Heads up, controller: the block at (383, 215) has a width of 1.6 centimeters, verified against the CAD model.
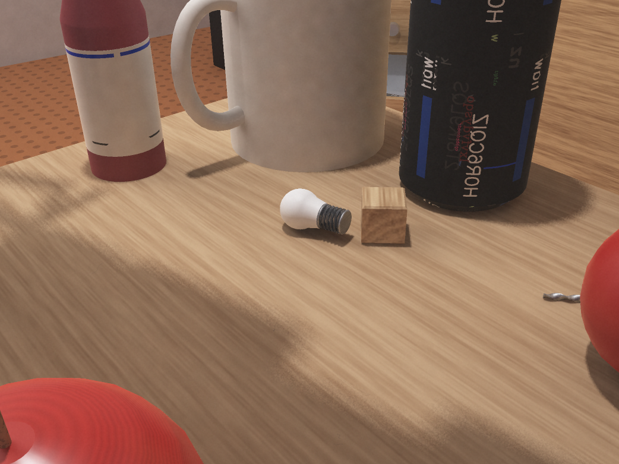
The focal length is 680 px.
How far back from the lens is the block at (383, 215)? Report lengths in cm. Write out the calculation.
Physical size = 1.6 cm (from the question)
Edges: (361, 215), (406, 215)
Apparent size = 406 - 361 = 45 px
Depth = focal length × physical size / apparent size = 680 × 1.6 / 45 = 24.2 cm
